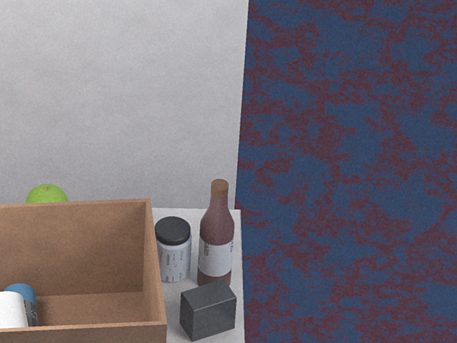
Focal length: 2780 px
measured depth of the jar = 15.8 feet.
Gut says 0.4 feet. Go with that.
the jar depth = 15.8 feet.
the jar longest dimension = 0.4 feet.
